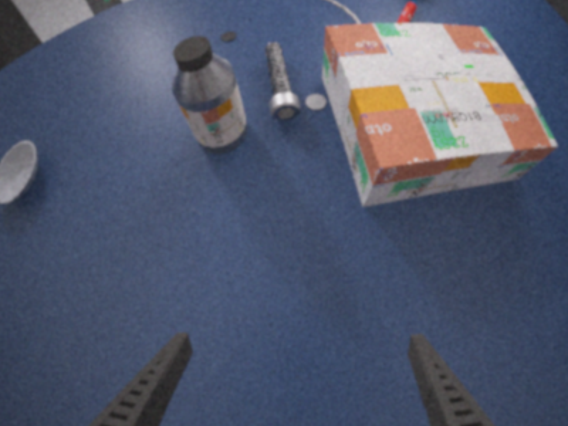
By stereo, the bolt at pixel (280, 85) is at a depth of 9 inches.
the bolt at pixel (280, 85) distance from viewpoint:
9 inches
